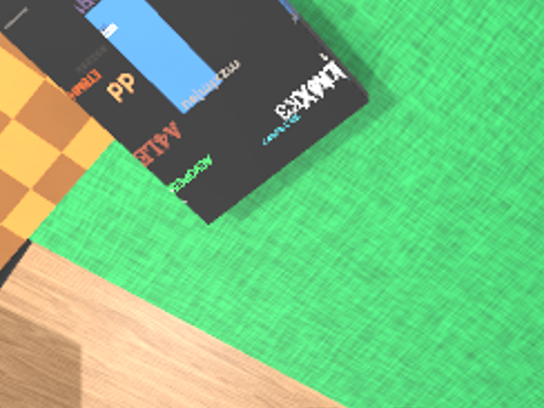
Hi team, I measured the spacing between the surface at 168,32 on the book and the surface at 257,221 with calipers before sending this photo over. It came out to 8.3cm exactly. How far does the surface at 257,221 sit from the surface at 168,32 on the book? 8.3cm
